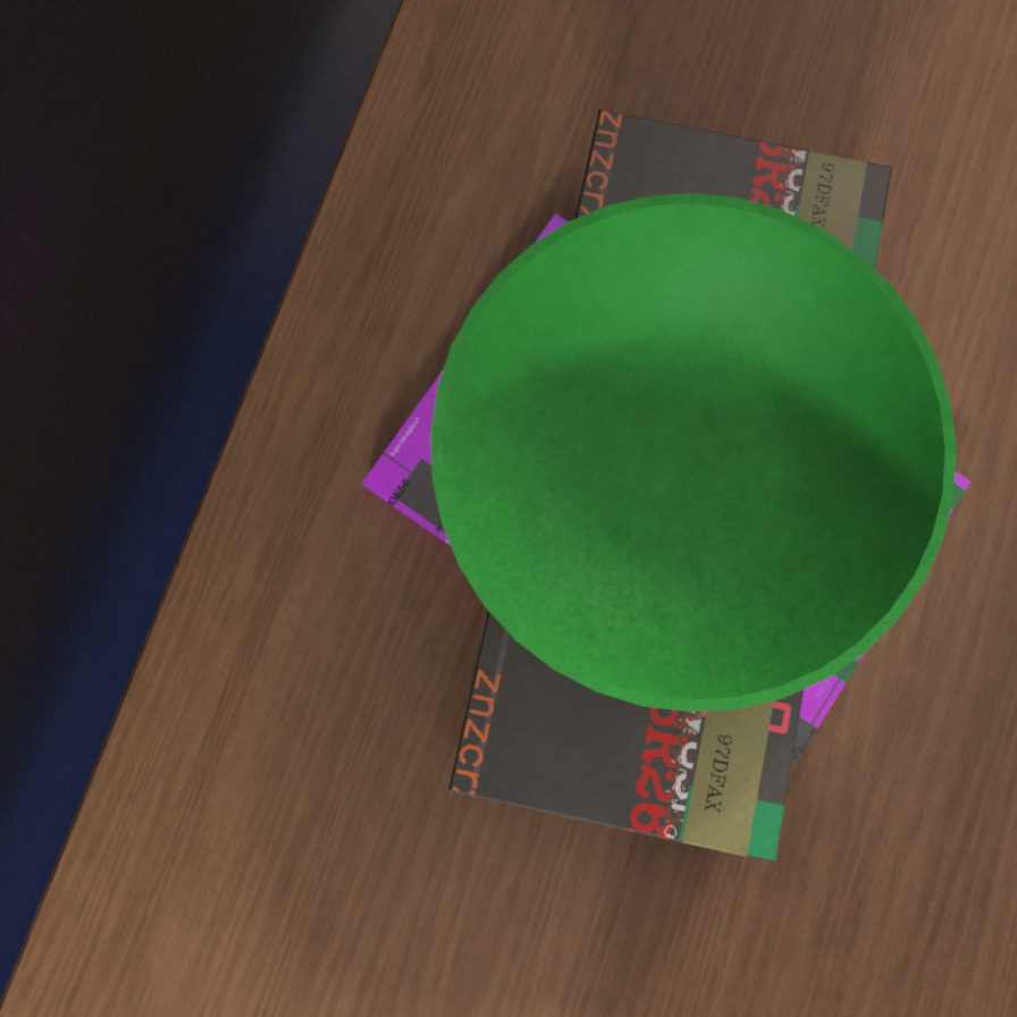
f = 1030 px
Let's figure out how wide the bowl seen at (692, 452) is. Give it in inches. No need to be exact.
5 inches
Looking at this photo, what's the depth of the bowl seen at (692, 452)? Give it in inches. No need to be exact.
12 inches
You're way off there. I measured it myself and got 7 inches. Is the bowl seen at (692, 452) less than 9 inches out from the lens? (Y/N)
Y
